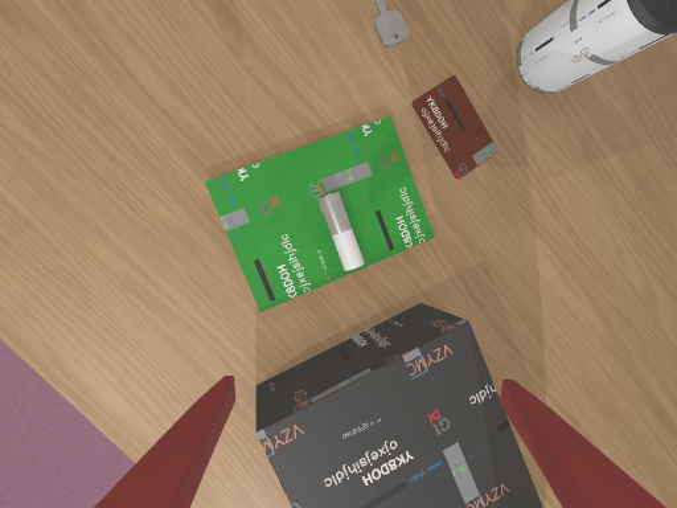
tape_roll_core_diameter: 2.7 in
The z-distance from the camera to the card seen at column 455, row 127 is 14.6 in.
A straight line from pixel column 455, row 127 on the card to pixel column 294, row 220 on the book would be 7.1 in long.
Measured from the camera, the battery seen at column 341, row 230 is 12.6 in away.
